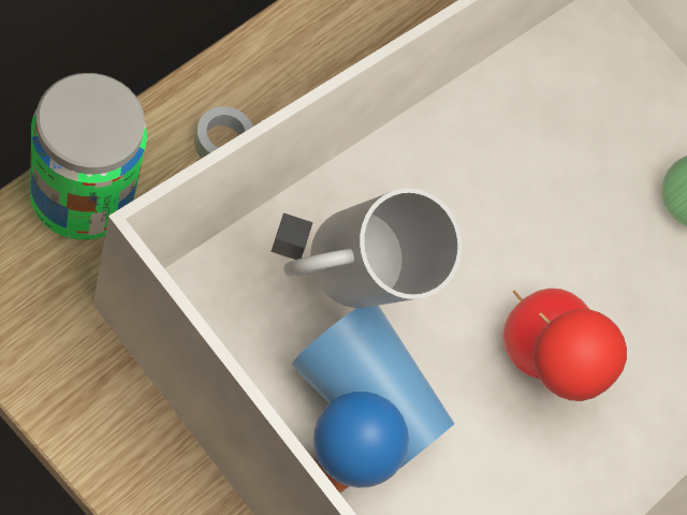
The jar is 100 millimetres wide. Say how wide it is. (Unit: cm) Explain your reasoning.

Physical span: about 10.0 cm (given)
Answer: 10.0 cm
